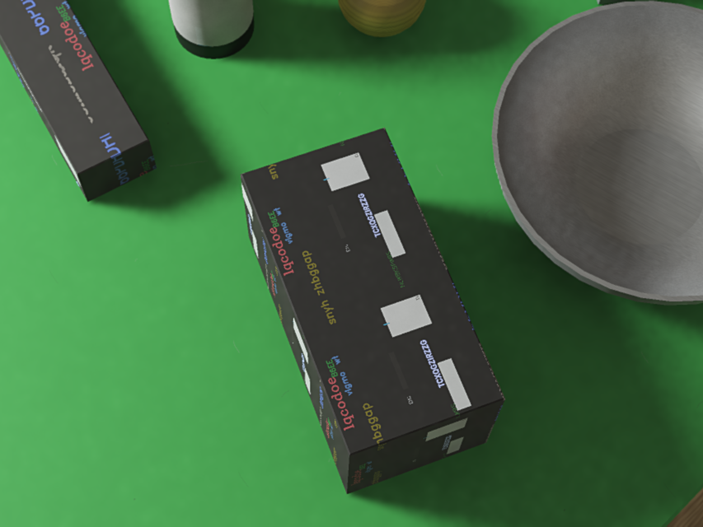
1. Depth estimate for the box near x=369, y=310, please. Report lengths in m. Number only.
0.658
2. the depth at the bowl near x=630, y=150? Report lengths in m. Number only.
0.789
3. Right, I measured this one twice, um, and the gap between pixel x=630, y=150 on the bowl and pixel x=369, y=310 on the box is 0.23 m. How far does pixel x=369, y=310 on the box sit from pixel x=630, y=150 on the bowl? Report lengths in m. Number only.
0.23
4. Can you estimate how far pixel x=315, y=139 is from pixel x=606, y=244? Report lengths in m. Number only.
0.19
